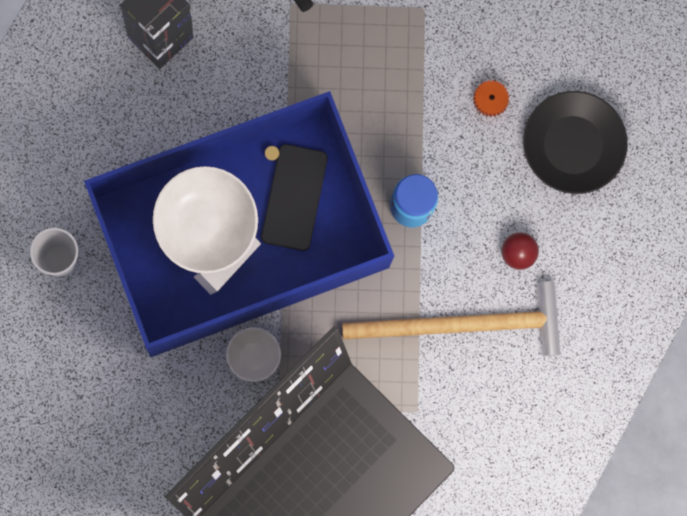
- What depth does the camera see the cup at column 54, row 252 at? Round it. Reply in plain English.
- Its depth is about 3 meters.
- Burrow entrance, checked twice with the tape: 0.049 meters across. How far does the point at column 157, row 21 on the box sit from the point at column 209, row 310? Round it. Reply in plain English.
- The distance is about 0.4 meters.
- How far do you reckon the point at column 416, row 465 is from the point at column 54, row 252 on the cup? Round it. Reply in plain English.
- Looks like 0.6 meters.
